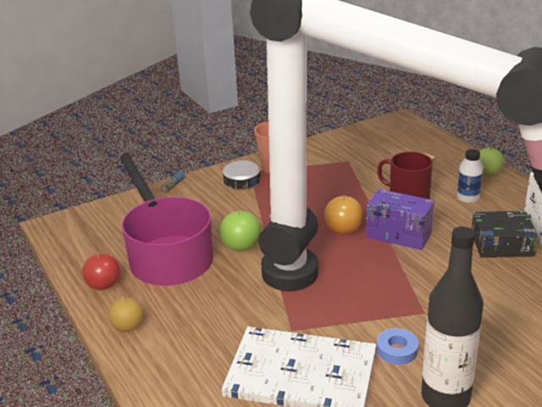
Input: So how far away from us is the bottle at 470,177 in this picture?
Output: Maybe 165 centimetres.
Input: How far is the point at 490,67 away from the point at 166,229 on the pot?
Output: Somewhere around 77 centimetres.
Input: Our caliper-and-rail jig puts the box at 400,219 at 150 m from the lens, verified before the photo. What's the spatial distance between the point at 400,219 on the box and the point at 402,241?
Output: Looks like 5 centimetres.
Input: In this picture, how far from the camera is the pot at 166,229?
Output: The pot at 166,229 sits about 159 centimetres away.
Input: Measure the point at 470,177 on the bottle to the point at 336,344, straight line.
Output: Somewhere around 56 centimetres.
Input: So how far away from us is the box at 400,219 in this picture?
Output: 150 m can't be right. It looks like about 152 centimetres.
